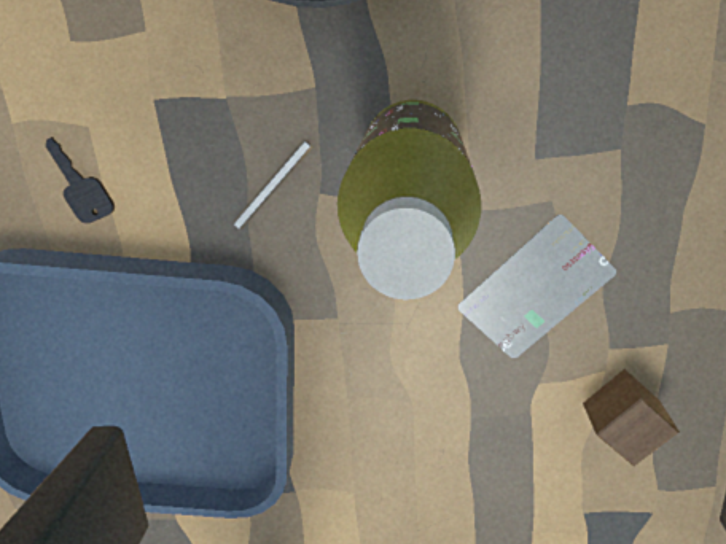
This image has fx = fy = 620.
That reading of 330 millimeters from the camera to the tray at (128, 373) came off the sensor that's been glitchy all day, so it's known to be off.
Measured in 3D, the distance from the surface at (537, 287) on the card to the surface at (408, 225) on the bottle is 211 millimeters.
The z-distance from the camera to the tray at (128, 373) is 419 millimeters.
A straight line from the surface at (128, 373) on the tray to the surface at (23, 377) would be 71 millimeters long.
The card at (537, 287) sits 374 millimeters from the camera.
